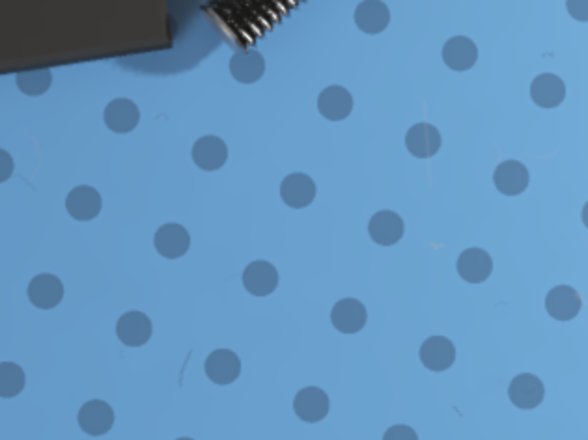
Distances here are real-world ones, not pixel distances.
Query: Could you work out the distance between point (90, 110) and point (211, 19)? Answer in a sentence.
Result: My estimate is 4.7 cm.
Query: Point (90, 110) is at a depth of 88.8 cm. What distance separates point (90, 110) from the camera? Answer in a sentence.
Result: The stated value is 88.8 cm.
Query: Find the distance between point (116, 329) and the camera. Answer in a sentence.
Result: It's 88.3 cm away.
